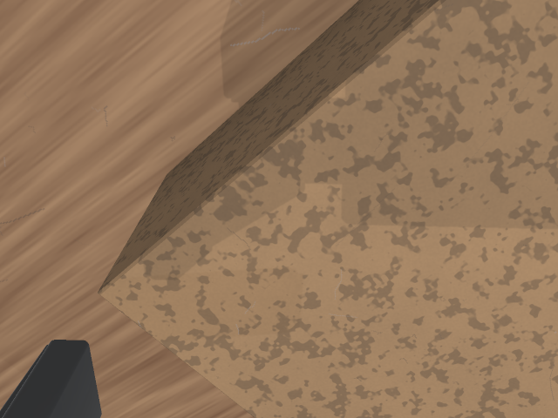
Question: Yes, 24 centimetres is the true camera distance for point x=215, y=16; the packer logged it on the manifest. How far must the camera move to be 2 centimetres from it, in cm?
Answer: 22

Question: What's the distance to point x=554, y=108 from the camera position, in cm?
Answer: 15

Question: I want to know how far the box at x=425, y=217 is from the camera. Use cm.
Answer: 17

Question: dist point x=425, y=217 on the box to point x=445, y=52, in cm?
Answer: 5

